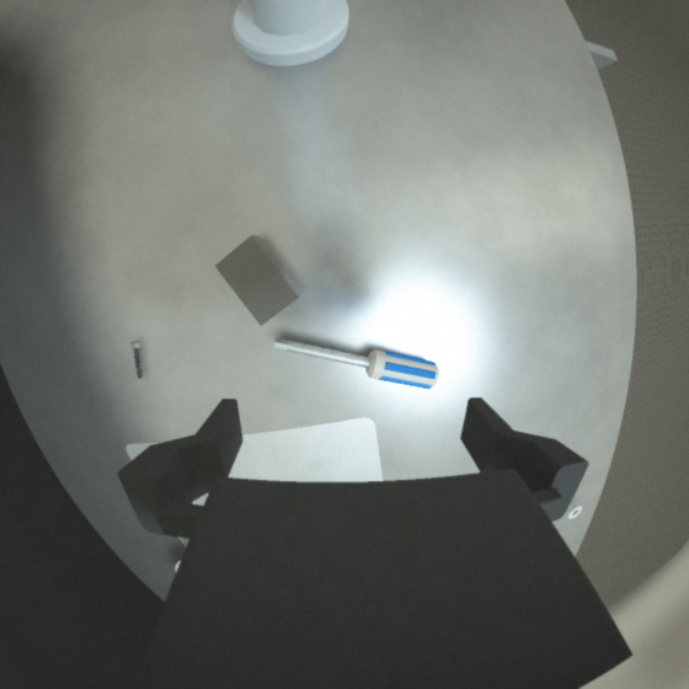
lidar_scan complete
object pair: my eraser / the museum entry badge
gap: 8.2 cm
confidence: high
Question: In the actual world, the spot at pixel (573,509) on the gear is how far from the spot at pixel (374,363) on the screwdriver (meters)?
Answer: 0.378 meters

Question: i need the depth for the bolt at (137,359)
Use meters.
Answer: 0.236 meters

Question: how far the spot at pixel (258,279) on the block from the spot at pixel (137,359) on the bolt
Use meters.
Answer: 0.137 meters

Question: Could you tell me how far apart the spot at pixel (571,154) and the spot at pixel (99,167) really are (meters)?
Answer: 0.413 meters

